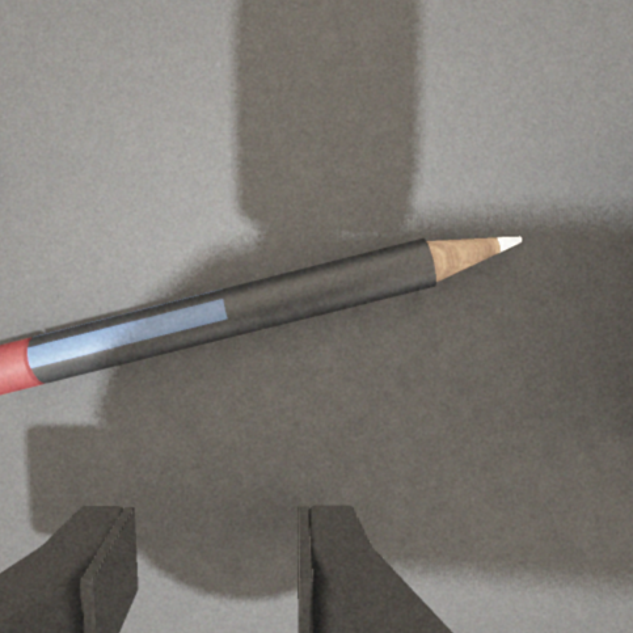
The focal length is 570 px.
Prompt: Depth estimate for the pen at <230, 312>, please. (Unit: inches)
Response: 4.7

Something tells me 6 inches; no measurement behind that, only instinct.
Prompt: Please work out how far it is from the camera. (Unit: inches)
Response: 4.7

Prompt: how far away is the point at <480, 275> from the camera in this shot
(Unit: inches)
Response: 5.1

